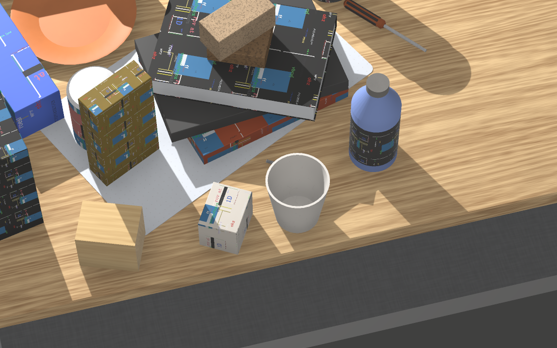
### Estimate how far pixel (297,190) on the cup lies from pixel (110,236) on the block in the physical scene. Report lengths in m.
Approximately 0.27 meters.

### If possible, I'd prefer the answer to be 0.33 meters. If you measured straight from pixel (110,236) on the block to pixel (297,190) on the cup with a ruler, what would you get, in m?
Around 0.27 meters.

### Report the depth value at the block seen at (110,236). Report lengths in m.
Close to 2.44 meters.

